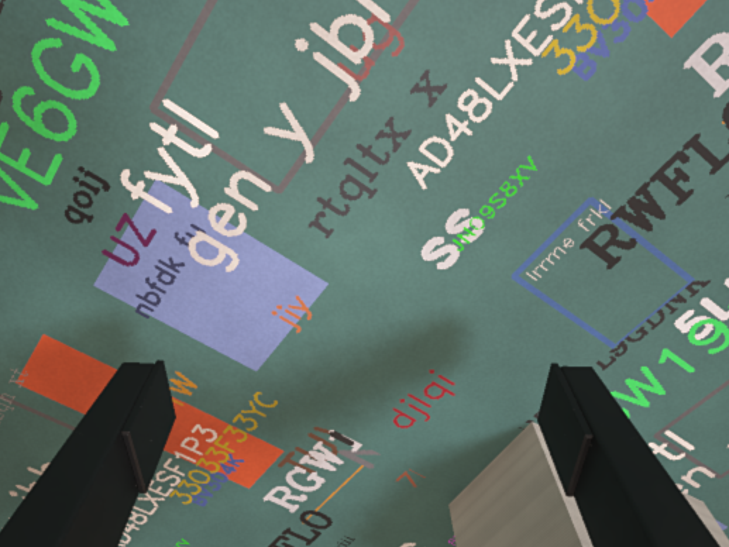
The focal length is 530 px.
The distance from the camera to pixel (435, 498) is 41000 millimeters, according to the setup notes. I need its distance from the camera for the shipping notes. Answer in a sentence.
41000 millimeters can't be right. It looks like about 163 millimeters.
